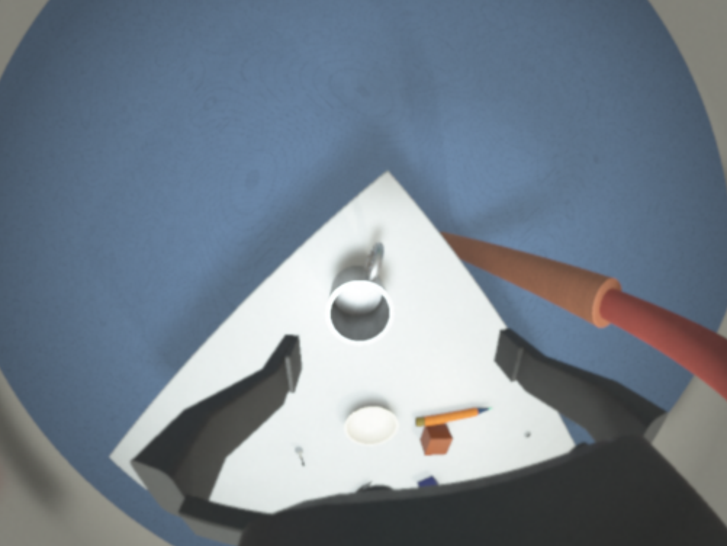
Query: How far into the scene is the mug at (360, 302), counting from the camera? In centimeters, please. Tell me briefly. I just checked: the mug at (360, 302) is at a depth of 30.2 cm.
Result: The camera is 30.2 cm from the mug at (360, 302).
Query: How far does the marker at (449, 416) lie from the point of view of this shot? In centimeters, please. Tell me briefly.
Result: The depth is 33.5 cm.
